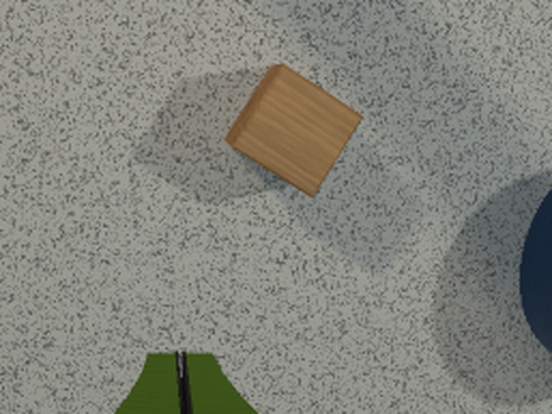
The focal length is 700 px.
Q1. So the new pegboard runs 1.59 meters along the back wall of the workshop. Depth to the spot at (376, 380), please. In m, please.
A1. 0.32 meters

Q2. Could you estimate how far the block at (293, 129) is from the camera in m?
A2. 0.25 meters

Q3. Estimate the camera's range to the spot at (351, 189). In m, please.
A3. 0.3 meters

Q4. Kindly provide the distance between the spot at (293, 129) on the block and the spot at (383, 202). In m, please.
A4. 0.07 meters

